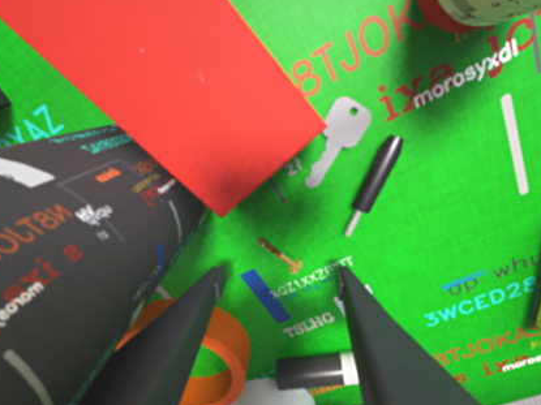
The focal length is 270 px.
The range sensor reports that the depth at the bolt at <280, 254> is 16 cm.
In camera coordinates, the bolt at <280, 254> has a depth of 16 cm.
